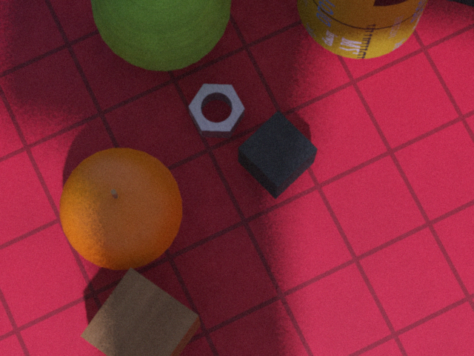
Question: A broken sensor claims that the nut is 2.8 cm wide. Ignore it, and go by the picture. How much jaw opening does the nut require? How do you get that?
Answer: Distance from the camera ≈ 59.8 cm
Edge pixels: (189, 110), (244, 110)
Apparent span = 244 - 189 = 55 px
Focal length ≈ 1130 px
Physical span = distance from the camera * apparent span / focal length = 59.8 * 55 / 1130 = 2.9 cm
